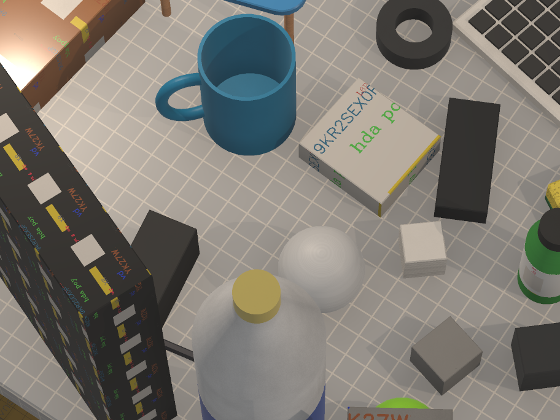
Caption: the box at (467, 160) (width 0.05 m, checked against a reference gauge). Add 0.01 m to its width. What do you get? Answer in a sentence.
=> That would be 0.06 m.
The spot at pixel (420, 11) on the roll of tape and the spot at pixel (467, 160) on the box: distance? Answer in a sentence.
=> It comes to 0.18 m.
